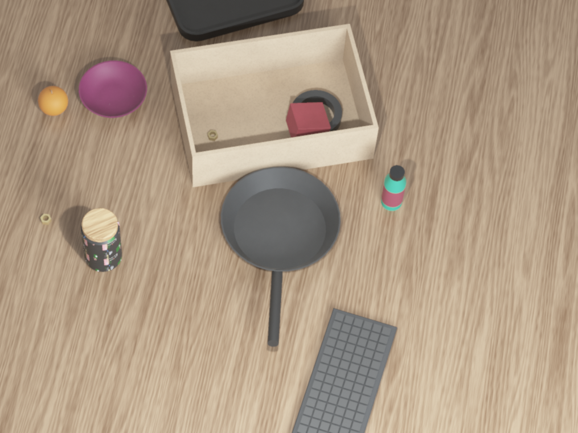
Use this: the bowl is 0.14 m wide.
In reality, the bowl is 0.14 m wide.
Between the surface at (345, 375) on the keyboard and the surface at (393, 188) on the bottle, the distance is 0.39 m.
